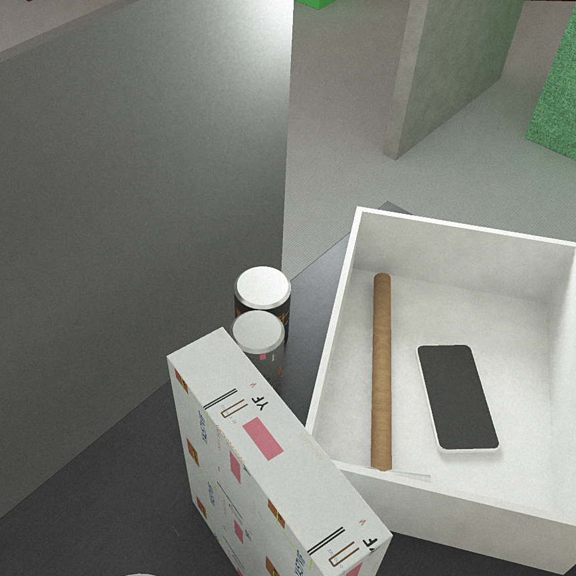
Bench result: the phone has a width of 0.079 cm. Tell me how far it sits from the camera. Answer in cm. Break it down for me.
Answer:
0.079 cm can't be right, so I'll go by the picture.
True size ≈ 7.9 cm
Edges: (427, 405), (484, 392)
Size in pixels = sqrt((484 - 427)^2 + (405 - 392)^2) = 58 px
Focal length ≈ 650 px
Depth = focal length * true size / size in pixels = 650 * 7.9 / 58 = 88.5 cm
